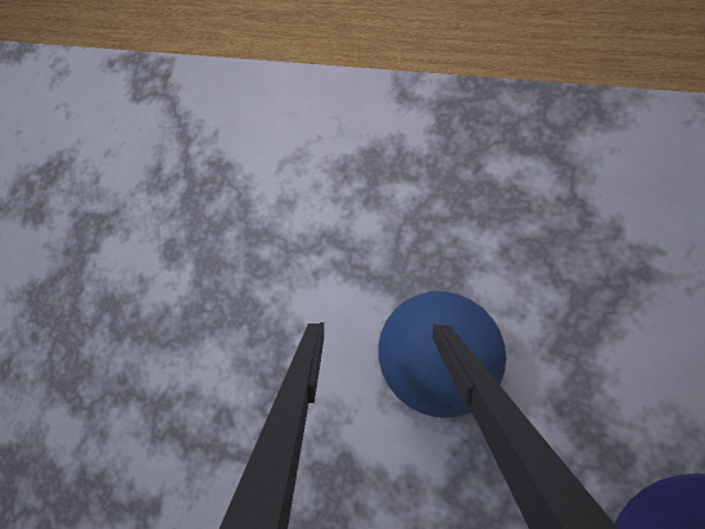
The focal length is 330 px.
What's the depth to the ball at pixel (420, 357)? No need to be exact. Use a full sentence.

The distance between the lens and the ball at pixel (420, 357) is 13 centimeters.

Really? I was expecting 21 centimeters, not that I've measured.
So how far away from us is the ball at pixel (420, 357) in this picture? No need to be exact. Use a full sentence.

The distance between the lens and the ball at pixel (420, 357) is 13 centimeters.

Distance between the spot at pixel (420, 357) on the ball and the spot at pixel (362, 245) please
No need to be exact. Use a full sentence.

Between the spot at pixel (420, 357) on the ball and the spot at pixel (362, 245), the distance is 9 centimeters.

